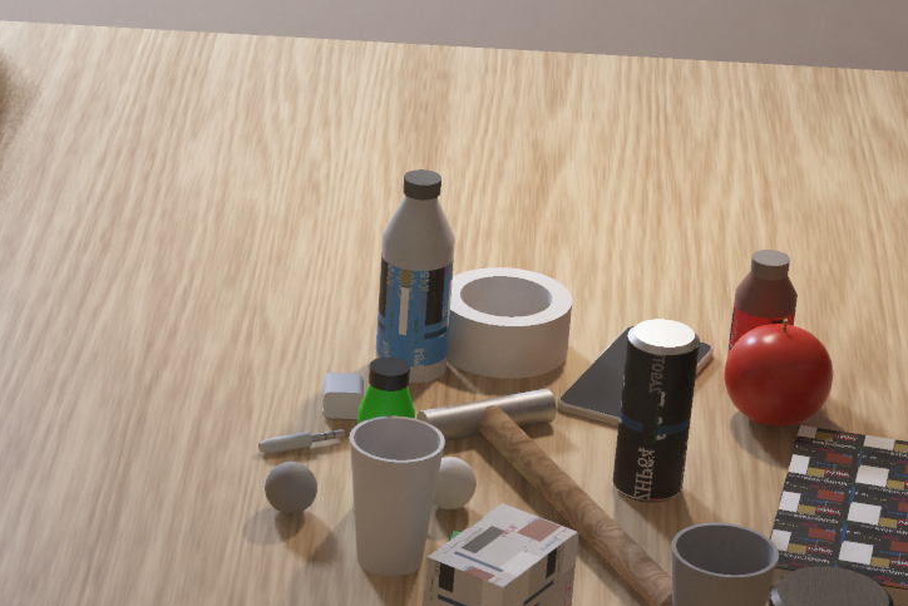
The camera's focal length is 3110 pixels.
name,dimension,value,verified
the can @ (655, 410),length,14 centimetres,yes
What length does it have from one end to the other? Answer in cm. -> 14 centimeters
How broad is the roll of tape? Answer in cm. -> 10 centimeters
